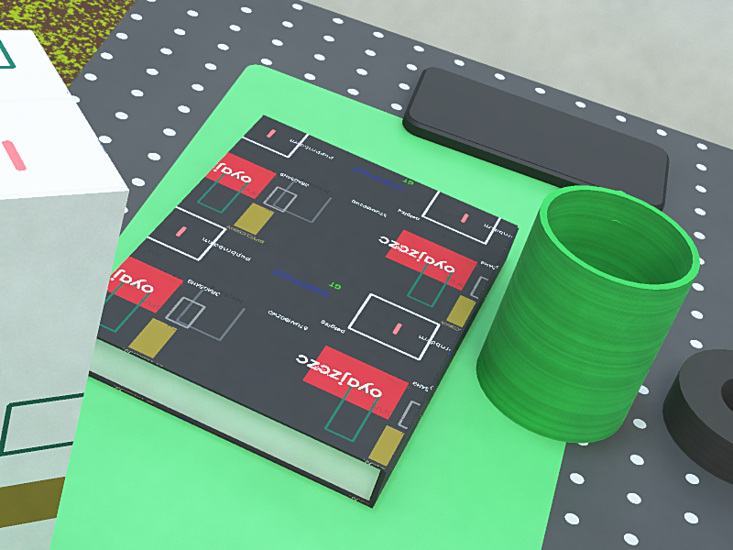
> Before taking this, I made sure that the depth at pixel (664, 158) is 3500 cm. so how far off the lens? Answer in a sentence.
I think there's been a mix-up: it looks like 85.1 cm, not 3500 cm.
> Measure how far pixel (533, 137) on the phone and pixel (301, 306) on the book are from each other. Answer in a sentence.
My estimate is 23.8 cm.
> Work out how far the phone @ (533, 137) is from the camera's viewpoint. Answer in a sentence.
I'd say 82.9 cm.
